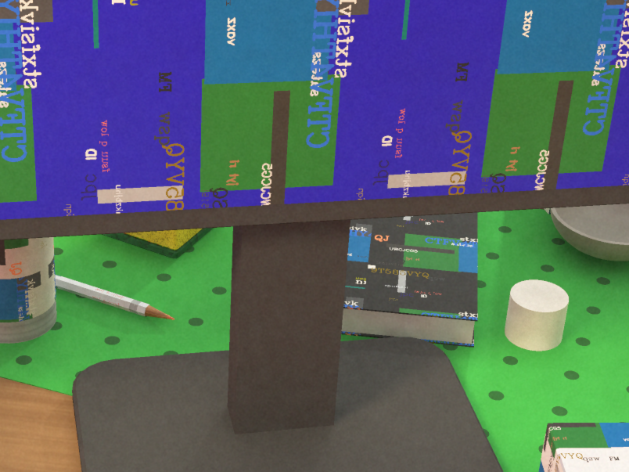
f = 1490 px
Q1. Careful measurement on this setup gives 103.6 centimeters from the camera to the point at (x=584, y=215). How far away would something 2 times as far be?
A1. That comes to 207.2 centimeters.

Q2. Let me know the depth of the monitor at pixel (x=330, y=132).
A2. The depth at the monitor at pixel (x=330, y=132) is 70.7 centimeters.

